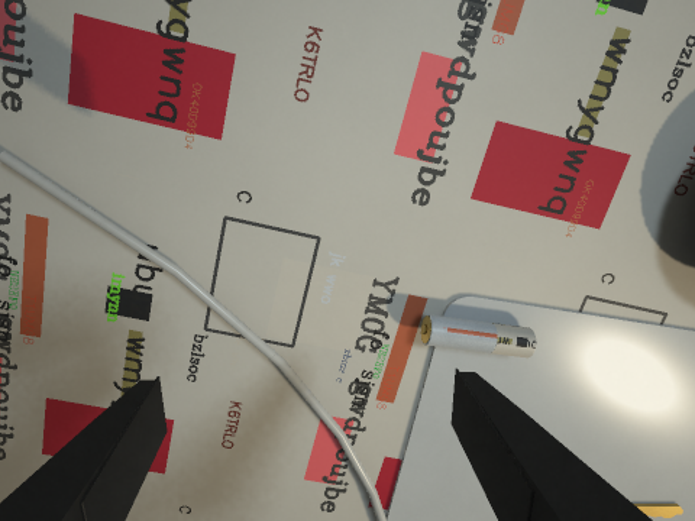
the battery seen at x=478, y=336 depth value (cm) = 20.2
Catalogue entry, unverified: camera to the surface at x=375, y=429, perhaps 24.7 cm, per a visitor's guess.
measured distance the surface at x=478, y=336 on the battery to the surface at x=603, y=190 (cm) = 8.6
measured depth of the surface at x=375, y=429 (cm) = 22.9
